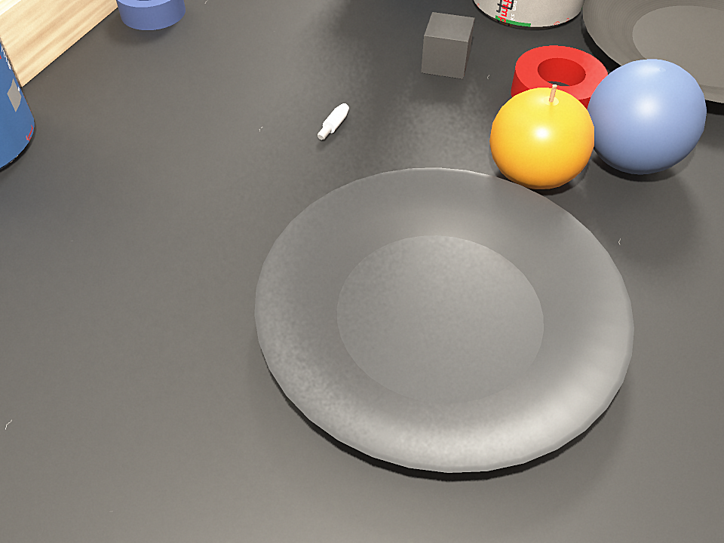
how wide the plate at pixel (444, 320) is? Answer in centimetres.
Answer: It measures about 18.5 cm.
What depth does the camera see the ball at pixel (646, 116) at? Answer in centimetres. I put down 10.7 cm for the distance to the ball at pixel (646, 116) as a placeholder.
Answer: The camera is 39.3 cm from the ball at pixel (646, 116).
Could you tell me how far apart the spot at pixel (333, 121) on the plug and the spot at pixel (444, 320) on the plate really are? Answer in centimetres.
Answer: Straight line: 16.6 cm.
